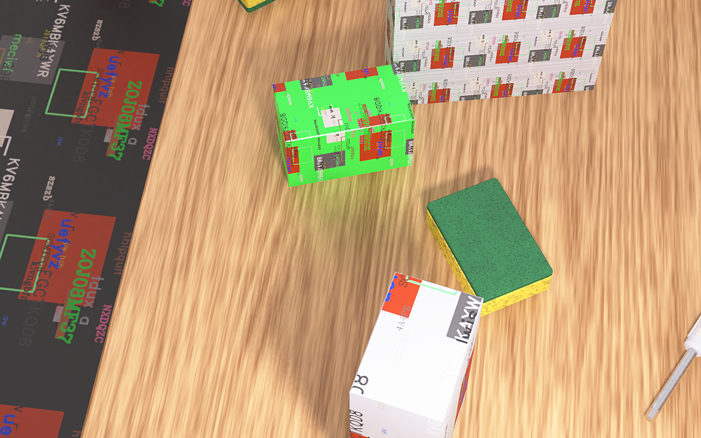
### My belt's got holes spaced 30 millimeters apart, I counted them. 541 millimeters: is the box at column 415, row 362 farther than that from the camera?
Yes.

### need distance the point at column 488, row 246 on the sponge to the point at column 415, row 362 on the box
Approx. 239 millimeters.

